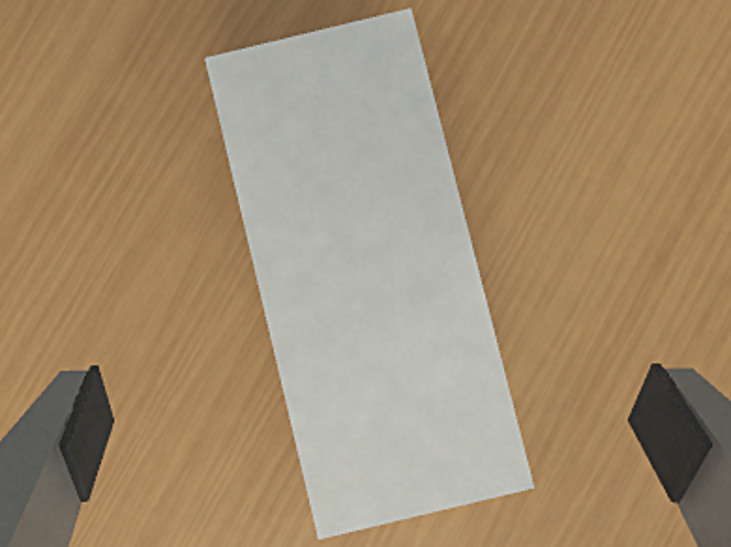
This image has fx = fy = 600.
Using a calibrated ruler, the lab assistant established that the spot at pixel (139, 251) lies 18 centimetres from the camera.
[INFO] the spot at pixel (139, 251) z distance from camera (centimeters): 18
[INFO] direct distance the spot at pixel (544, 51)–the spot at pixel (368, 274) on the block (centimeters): 9.7
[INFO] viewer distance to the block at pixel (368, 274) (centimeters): 15.2
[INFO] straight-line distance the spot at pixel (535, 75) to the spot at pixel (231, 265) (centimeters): 11.1
